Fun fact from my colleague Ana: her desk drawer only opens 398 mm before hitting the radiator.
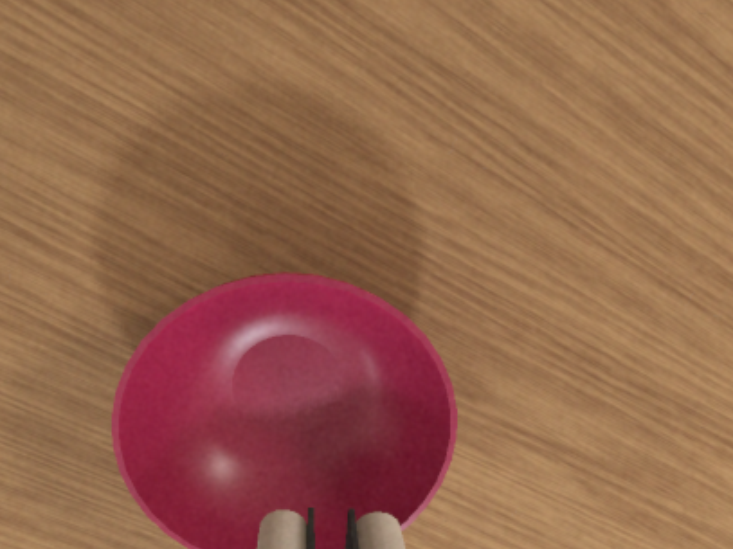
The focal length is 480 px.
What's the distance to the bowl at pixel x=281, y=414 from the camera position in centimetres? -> About 26 centimetres.
